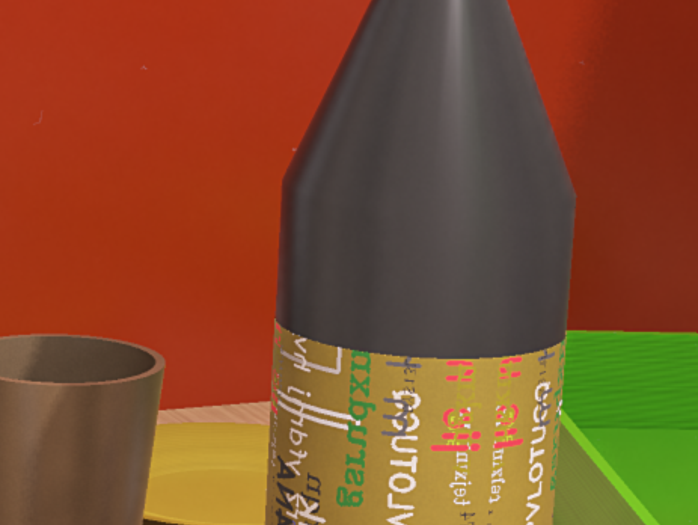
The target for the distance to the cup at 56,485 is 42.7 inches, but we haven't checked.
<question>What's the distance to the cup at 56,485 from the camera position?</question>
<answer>30.2 inches</answer>
